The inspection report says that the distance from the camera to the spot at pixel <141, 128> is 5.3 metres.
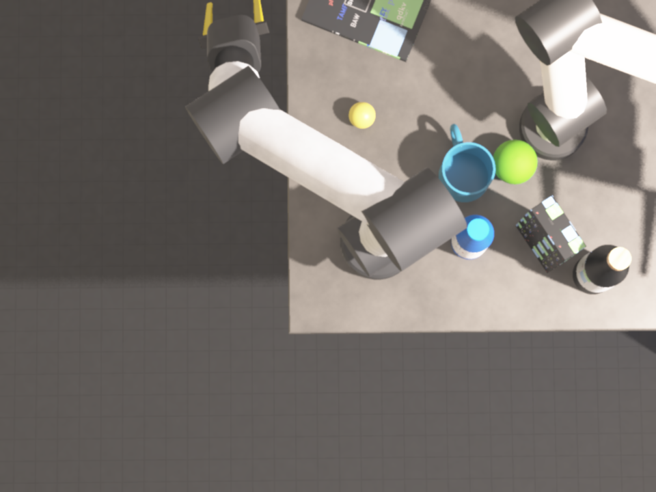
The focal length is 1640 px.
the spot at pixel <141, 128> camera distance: 5.3 metres
